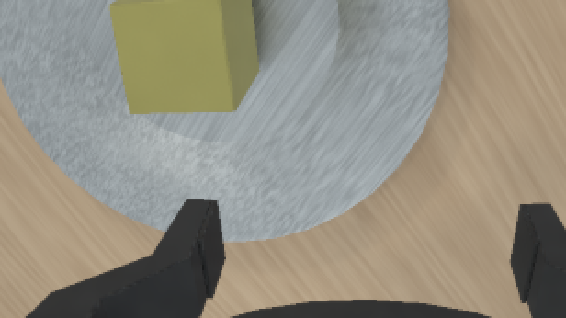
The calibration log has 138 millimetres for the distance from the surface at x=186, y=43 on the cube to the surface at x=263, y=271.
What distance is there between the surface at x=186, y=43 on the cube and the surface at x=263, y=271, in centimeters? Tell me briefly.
13.8 cm
